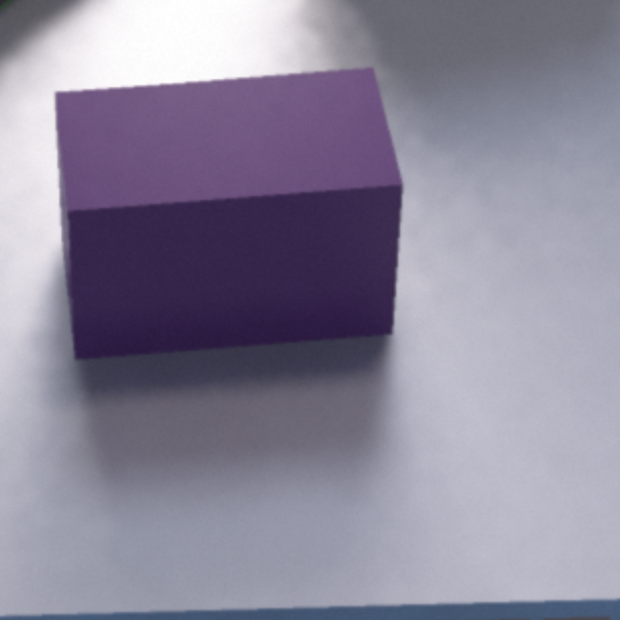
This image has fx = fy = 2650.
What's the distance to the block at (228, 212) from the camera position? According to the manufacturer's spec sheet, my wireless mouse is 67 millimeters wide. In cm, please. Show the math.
Real span ≈ 9.0 cm
Opposite edges: (62, 226), (400, 200)
Apparent span = √((400 - 62)² + (226 - 200)²) = 339 px
Distance = focal length · real span / apparent span = 2650 · 9.0 / 339 = 70.4 cm
